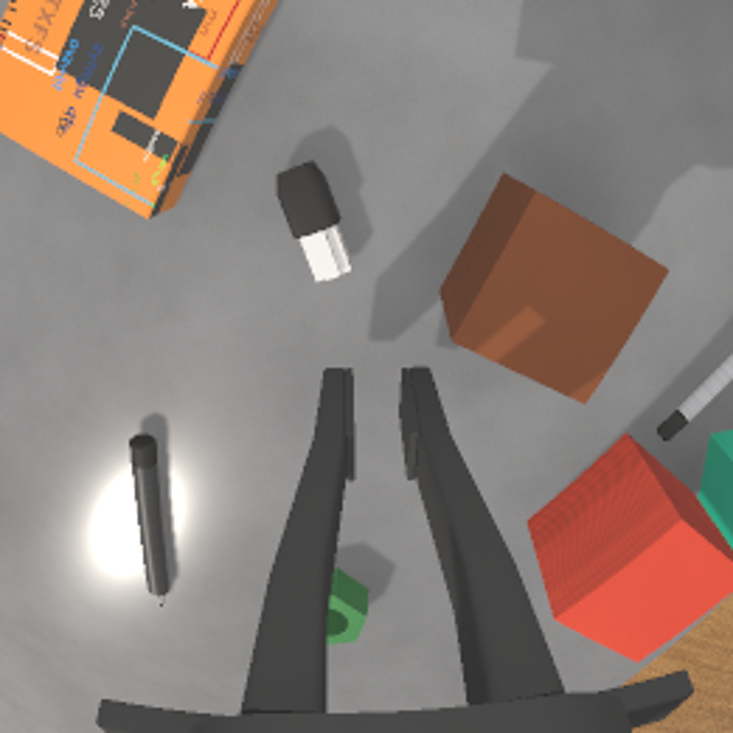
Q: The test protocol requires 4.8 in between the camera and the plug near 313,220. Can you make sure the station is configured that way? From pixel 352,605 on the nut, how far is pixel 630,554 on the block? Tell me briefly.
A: About 4.5 in, straight-line.
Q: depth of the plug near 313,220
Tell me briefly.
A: Estimated at 6.5 in.
